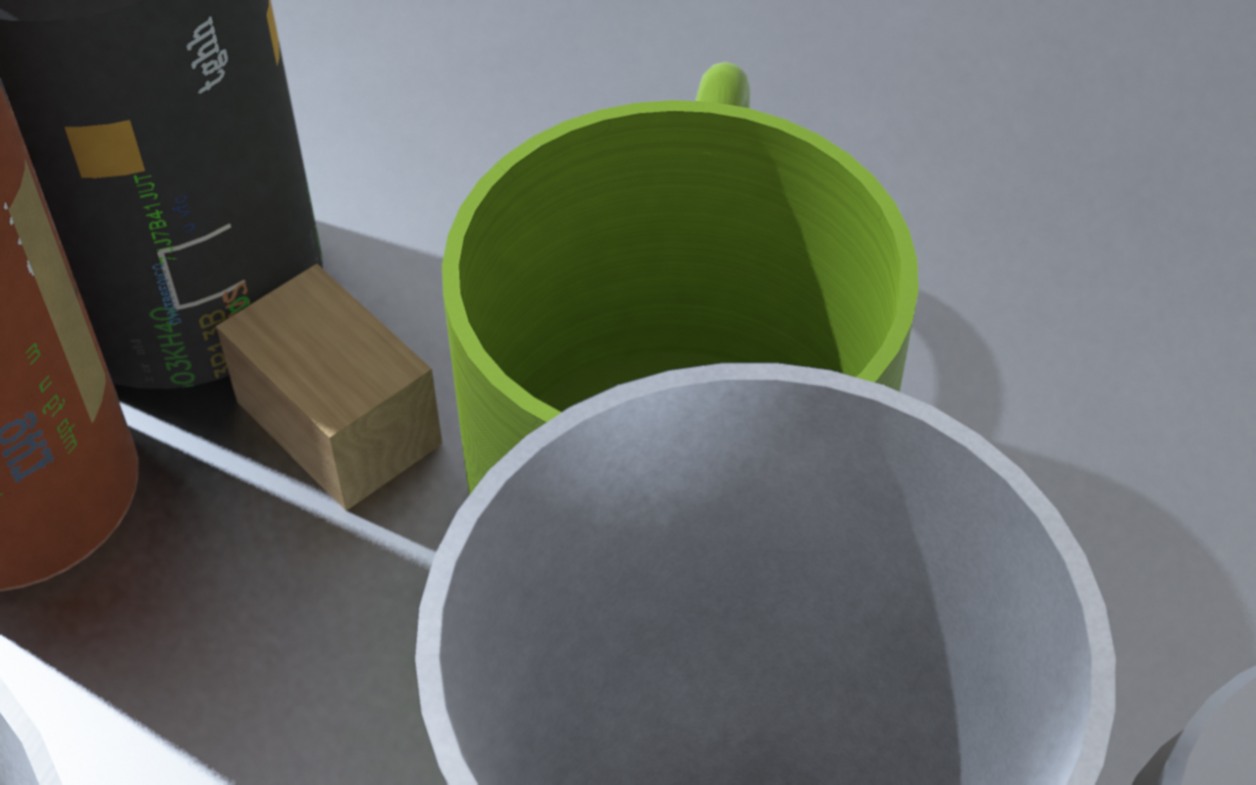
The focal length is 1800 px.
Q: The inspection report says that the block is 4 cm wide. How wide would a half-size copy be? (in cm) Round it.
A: 2
